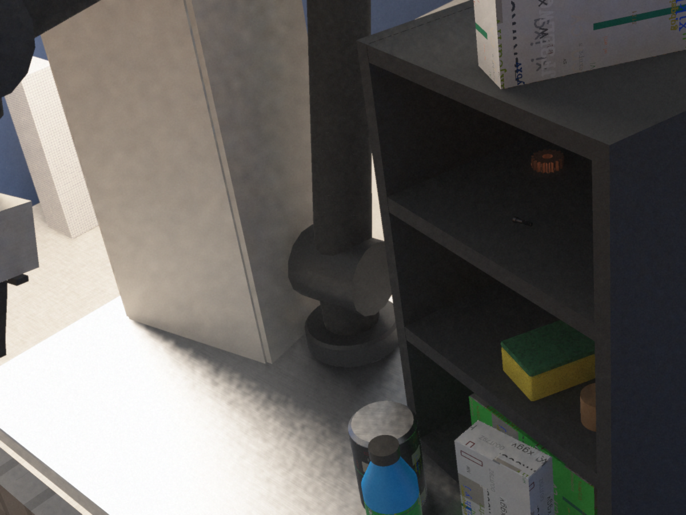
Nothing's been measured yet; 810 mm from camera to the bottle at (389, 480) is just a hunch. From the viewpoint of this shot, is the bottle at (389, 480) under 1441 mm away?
Yes.
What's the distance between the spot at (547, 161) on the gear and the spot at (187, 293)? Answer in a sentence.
I get 584 mm.
